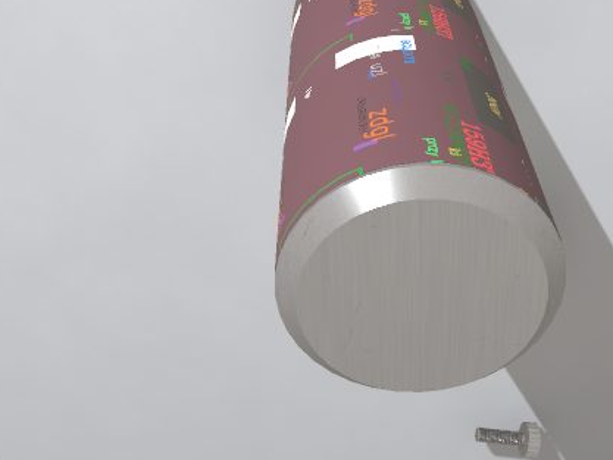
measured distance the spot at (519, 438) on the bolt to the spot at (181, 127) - 189 millimetres.
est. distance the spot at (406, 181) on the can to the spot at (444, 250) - 15 millimetres.
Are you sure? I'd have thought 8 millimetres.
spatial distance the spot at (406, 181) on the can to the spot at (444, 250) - 15 millimetres.
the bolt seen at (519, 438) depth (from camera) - 363 millimetres.
